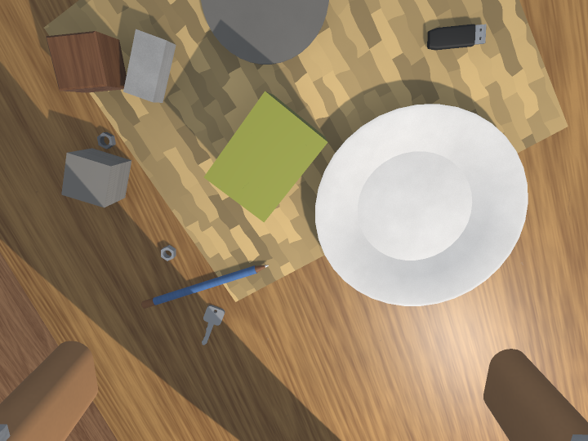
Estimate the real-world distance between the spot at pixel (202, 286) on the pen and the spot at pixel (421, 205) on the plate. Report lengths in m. about 0.226 meters
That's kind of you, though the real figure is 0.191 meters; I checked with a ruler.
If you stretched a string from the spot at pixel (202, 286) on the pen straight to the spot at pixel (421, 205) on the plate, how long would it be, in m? 0.191 meters
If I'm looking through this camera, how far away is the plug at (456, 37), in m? about 0.25 meters
